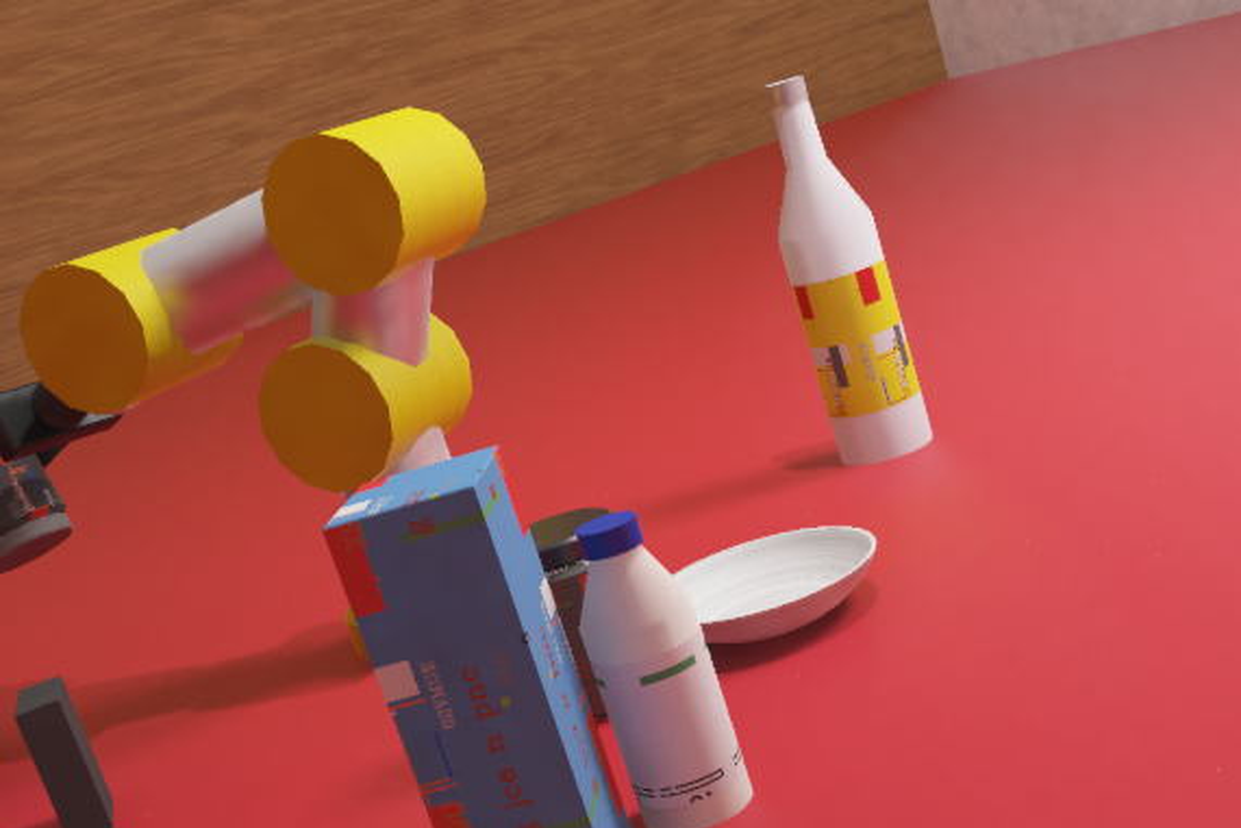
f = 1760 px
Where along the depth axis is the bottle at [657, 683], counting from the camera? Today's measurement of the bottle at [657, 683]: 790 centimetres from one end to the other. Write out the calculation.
790 centimetres can't be right, so I'll go by the picture.
Real size ≈ 15.7 cm
Opposite edges: (602, 516), (706, 827)
Size in the image = sqrt((706 - 602)^2 + (827 - 516)^2) = 328 px
Depth = focal length * real size / size in the image = 1760 * 15.7 / 328 = 84.2 cm
